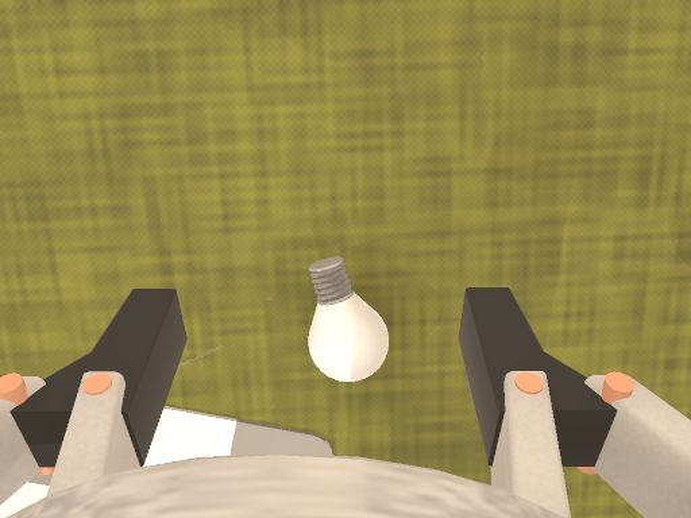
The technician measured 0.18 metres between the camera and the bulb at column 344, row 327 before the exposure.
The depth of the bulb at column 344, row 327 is 0.18 metres.
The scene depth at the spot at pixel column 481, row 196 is 0.196 metres.
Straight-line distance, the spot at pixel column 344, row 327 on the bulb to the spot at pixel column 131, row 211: 0.083 metres.
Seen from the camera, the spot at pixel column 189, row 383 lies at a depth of 0.208 metres.
